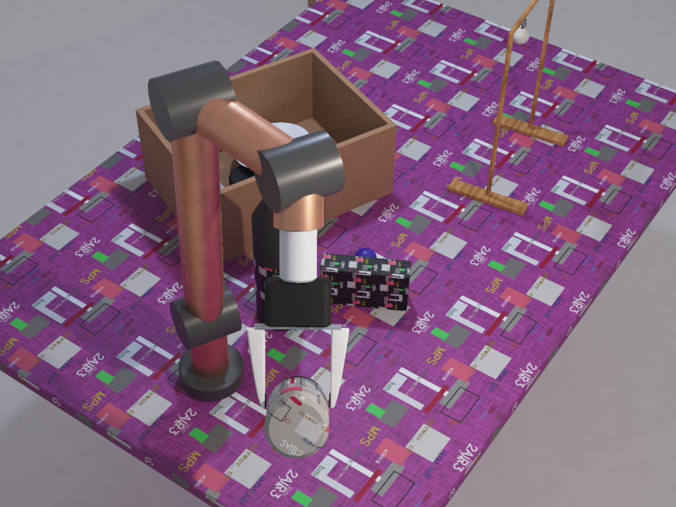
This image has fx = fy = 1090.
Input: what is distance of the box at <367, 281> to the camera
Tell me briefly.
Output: It's 1.92 meters away.
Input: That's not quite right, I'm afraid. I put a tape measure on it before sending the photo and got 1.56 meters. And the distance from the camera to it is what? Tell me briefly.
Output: Based on your figure, 1.56 meters.
